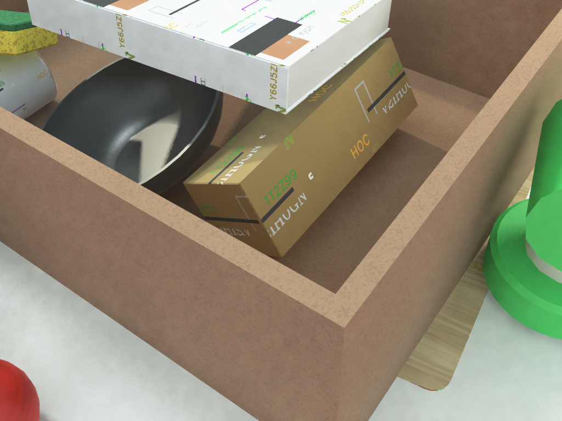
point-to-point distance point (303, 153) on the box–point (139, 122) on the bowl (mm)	197
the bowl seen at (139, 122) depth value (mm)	608
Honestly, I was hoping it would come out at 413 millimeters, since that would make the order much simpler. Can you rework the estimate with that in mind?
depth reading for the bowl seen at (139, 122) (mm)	608
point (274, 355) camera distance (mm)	344
